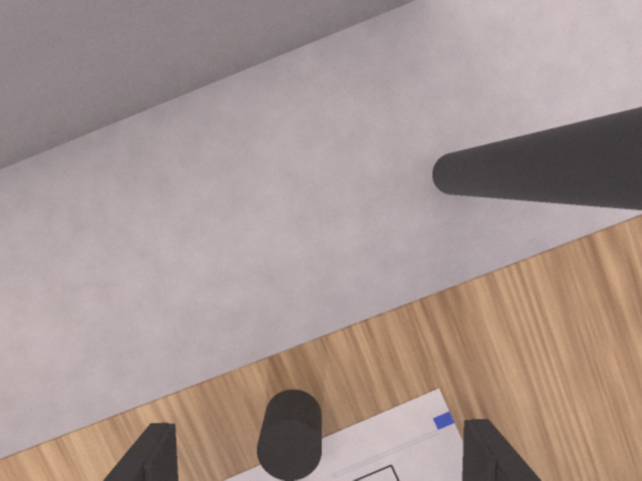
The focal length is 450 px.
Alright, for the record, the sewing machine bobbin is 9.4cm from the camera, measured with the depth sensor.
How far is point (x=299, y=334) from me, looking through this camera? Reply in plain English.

Depth: 101cm.

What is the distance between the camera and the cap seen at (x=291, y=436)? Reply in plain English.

Somewhere near 13.3cm.

